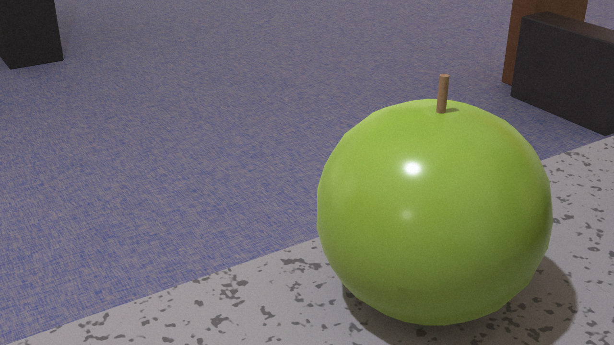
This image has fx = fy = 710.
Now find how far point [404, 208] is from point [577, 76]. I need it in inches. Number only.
81.7
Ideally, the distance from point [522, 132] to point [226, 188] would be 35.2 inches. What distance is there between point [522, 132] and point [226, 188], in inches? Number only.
35.4
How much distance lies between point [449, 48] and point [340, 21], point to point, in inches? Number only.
21.8
